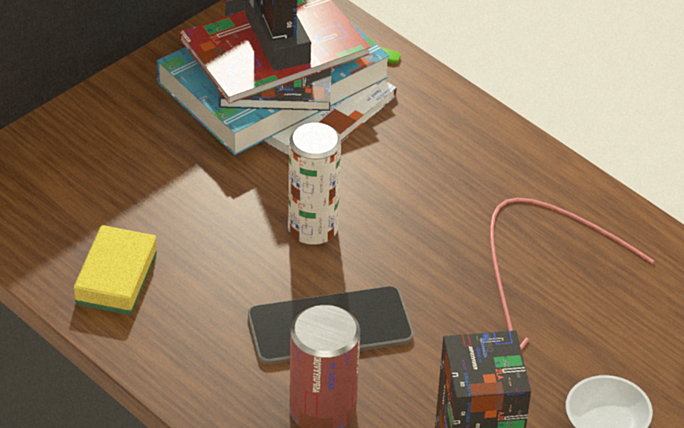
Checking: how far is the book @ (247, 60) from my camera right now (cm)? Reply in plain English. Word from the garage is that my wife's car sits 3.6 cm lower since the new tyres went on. Looks like 238 cm.
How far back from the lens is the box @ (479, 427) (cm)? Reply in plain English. About 191 cm from the camera.
